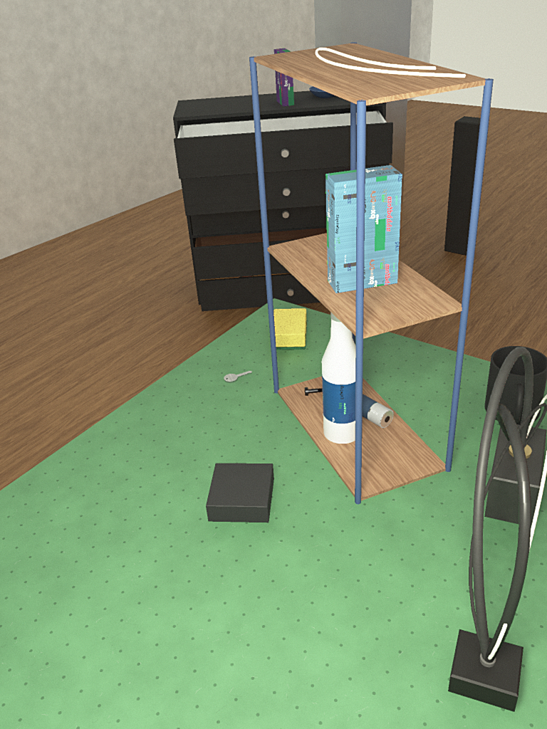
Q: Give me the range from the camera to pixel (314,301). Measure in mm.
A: approximately 2843 mm
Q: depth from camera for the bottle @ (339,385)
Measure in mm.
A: approximately 1033 mm
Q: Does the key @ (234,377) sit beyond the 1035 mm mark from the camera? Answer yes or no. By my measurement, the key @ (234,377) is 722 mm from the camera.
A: no
